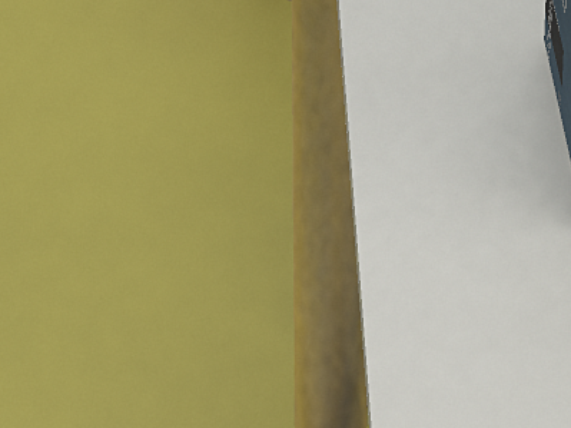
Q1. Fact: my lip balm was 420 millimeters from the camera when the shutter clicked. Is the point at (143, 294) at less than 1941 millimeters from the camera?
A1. yes

